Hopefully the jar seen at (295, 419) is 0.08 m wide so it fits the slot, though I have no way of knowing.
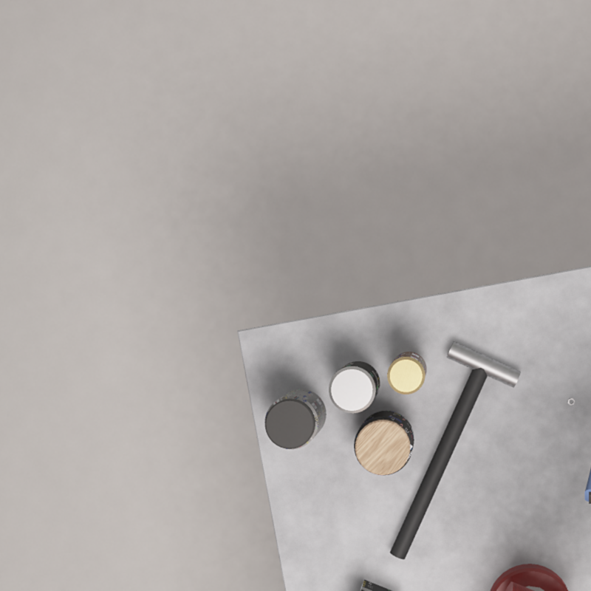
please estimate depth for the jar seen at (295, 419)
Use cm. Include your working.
Physical size: about 7.2 cm
Endpoints: (277, 400), (313, 437)
Size in pixels = sqrt((313 - 277)^2 + (437 - 400)^2) = 52 px
Focal length: about 1210 px
Depth = focal length * physical size / size in pixels = 1210 * 7.2 / 52 = 167.5 cm
